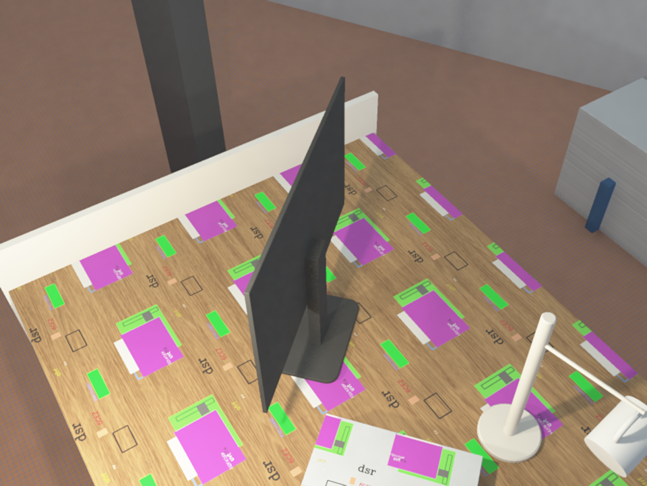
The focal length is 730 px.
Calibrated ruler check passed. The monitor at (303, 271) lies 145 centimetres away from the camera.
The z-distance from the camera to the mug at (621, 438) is 115.1 centimetres.
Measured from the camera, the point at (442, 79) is 358 centimetres away.
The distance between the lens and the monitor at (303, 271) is 145 centimetres.
